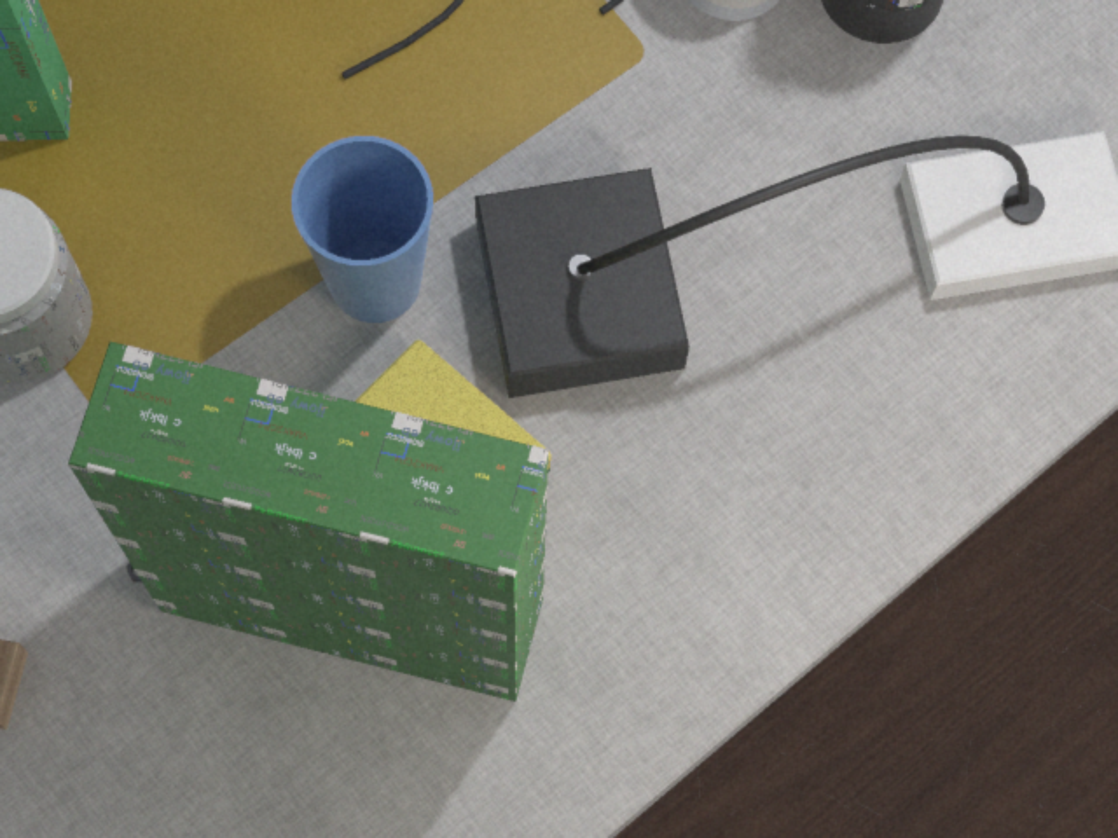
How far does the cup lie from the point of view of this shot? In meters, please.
1.285 m.
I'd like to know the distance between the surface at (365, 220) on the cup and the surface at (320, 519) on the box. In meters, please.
0.344 m.
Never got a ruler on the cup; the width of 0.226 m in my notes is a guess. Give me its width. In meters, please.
0.074 m.
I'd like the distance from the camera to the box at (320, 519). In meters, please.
0.978 m.
